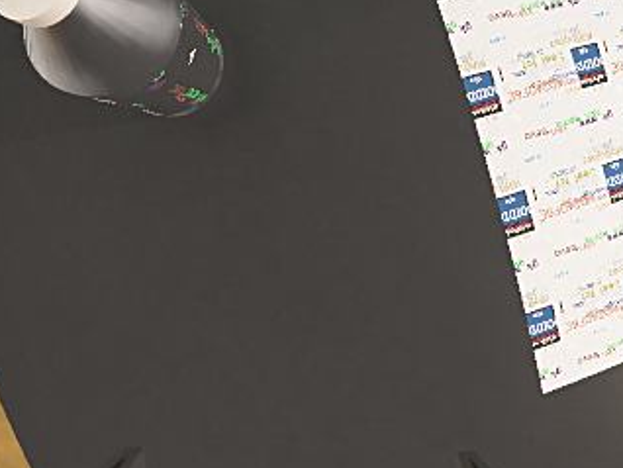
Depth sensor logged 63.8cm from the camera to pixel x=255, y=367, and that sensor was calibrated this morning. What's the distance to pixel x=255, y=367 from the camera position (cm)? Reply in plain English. It's 63.8 centimetres, as stated.
